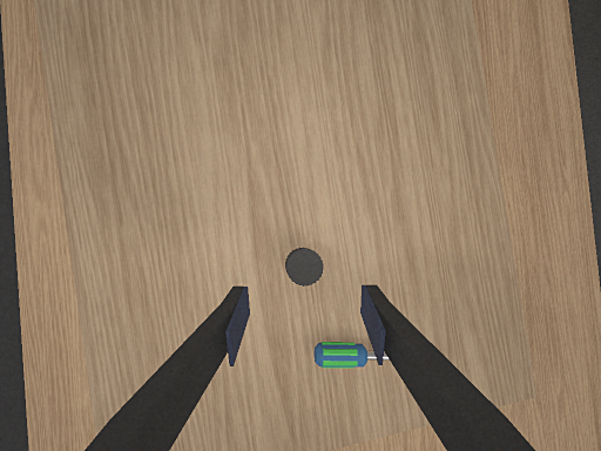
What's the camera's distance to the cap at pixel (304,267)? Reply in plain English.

It's 21.4 centimeters away.

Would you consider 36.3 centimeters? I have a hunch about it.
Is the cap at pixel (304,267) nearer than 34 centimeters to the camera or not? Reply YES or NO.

YES

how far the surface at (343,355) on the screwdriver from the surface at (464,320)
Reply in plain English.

Estimated: 12.5 centimeters.

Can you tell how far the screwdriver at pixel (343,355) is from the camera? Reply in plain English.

Maybe 21.8 centimeters.

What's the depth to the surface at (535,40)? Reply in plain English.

Close to 27 centimeters.

